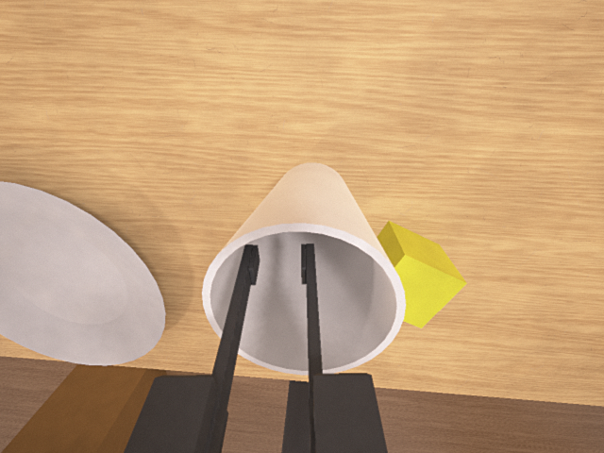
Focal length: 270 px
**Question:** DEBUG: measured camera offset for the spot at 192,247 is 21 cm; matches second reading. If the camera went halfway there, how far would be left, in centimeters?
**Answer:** 10.5 cm

